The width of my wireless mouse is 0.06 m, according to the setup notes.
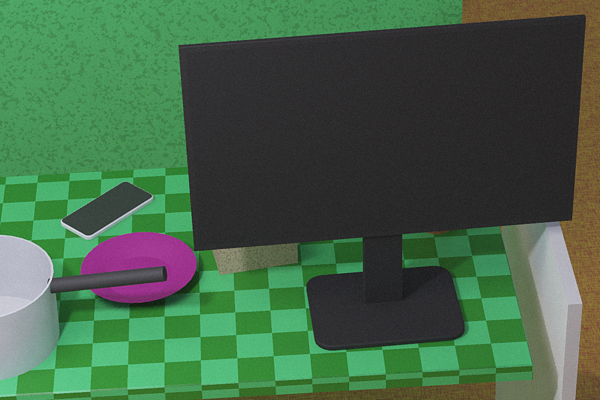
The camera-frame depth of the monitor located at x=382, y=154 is 2.62 m.
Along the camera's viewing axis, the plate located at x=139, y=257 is 2.9 m out.
